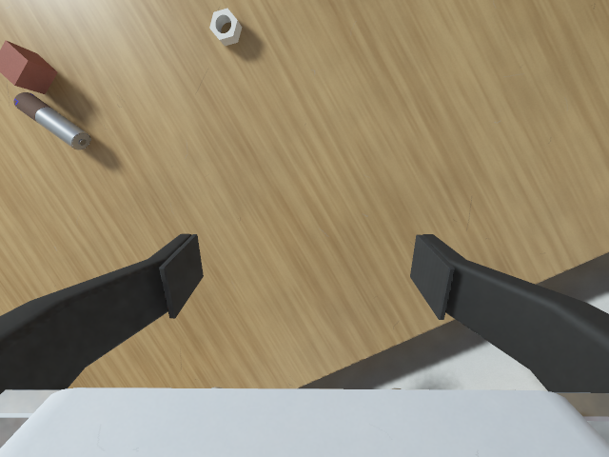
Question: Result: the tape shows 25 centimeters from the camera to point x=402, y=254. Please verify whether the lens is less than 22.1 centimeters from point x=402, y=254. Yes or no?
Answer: No

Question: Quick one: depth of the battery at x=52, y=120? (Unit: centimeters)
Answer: 25.4

